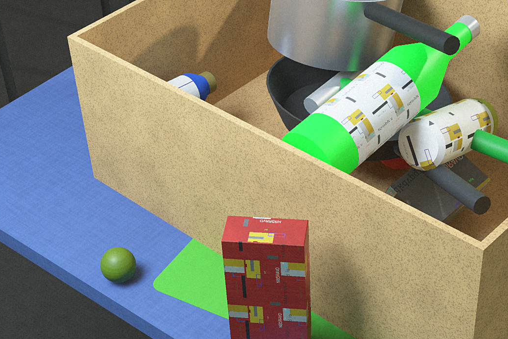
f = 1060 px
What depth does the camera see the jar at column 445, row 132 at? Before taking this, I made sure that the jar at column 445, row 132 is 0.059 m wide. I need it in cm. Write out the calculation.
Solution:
Real size = 5.9 cm (as stated)
Edge pixels: (437, 109), (459, 156)
Size in the image = √((459 − 437)² + (156 − 109)²) = 52 px
Depth = focal length × real size / size in the image = 1060 × 5.9 / 52 = 120.3 cm
